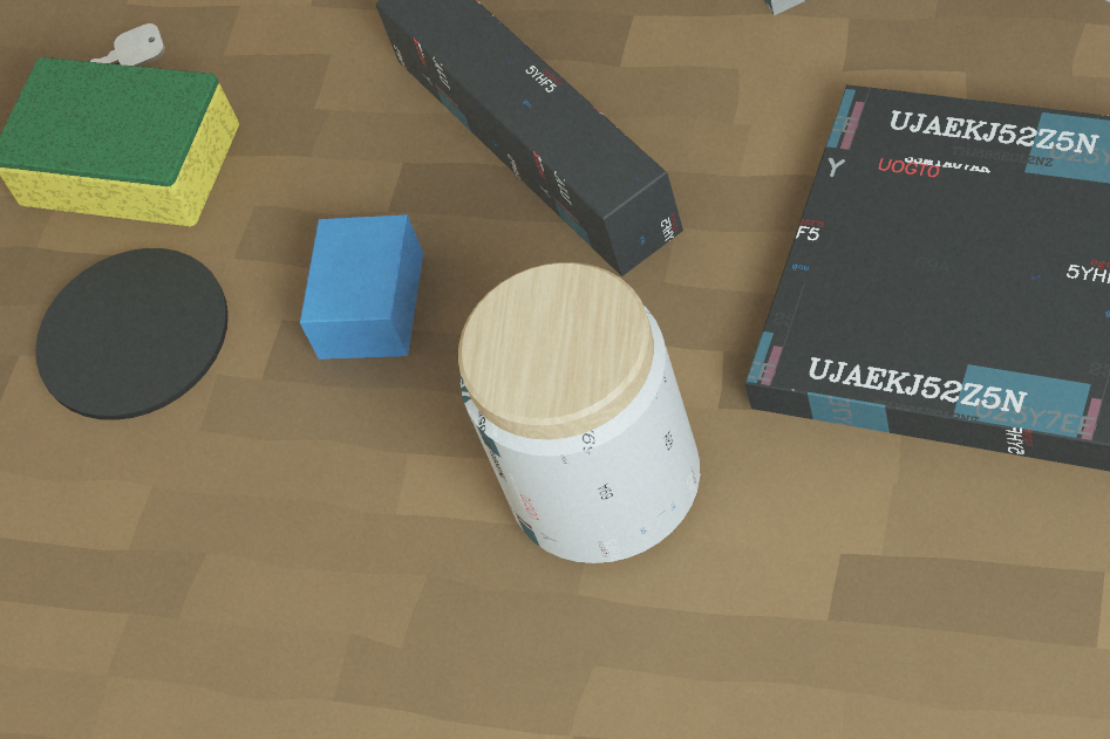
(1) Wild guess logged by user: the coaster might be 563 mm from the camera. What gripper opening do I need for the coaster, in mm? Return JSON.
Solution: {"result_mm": 97}
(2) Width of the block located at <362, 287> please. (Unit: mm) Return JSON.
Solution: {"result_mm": 51}
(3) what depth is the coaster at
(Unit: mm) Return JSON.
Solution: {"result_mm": 1176}
